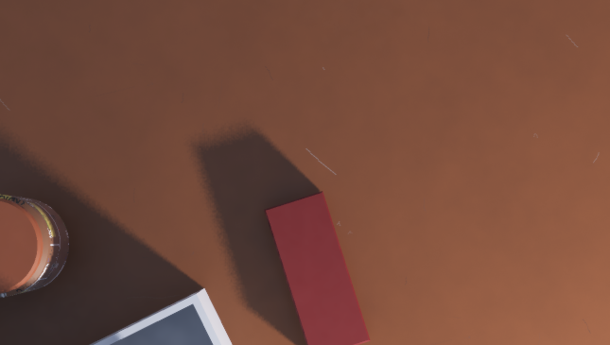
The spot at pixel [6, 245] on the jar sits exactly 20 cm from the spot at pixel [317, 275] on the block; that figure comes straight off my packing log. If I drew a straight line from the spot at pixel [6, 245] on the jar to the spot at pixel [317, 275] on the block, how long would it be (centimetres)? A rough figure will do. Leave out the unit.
20
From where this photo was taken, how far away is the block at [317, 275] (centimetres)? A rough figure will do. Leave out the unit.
95
